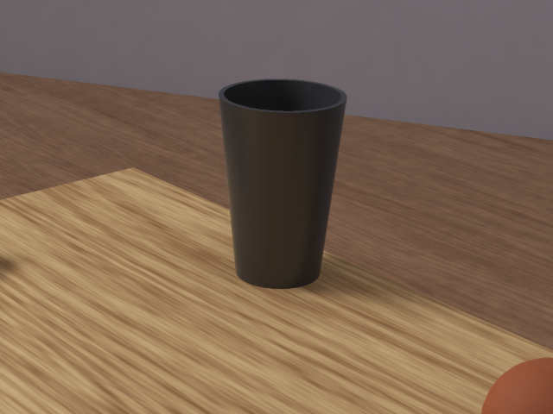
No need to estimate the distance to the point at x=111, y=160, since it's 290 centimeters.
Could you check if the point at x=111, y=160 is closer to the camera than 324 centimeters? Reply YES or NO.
YES
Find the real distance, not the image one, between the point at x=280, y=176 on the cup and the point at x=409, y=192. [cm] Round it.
In the real scene, the point at x=280, y=176 on the cup and the point at x=409, y=192 are separated by 226 centimeters, point to point.
